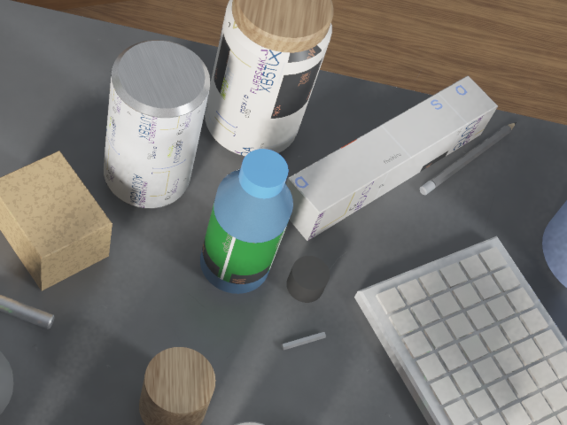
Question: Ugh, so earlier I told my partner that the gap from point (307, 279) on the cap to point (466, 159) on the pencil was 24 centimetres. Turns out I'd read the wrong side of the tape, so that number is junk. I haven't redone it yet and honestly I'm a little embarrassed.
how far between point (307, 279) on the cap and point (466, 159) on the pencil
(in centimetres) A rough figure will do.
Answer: 19 centimetres

